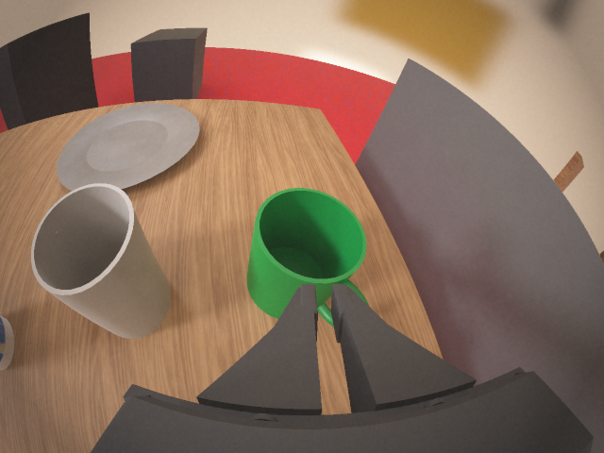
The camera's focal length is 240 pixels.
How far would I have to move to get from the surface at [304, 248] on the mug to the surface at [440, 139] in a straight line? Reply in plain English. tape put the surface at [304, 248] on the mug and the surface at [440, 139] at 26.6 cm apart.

Straight line: 26.6 cm.

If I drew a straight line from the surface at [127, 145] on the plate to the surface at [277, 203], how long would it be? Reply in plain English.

20.7 cm

